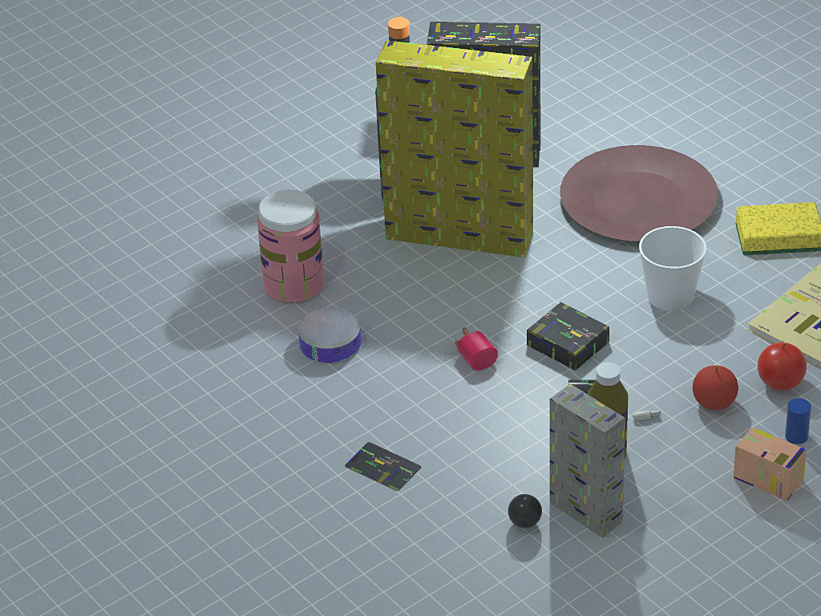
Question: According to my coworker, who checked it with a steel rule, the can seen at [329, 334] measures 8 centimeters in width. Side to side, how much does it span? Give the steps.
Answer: Real size = 8.0 cm (from the question)
No estimate is needed, so the answer is 8.0 cm.
